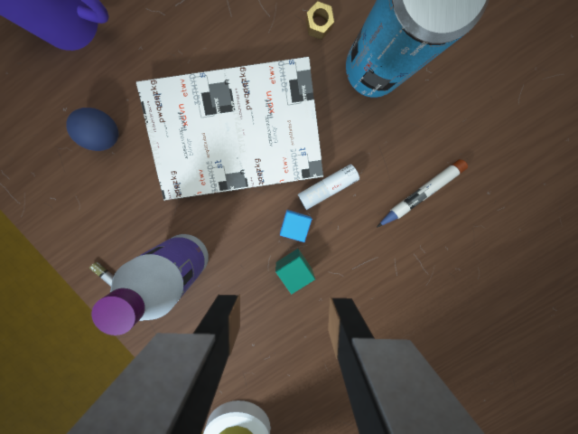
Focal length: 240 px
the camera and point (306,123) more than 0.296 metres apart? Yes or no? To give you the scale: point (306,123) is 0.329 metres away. yes
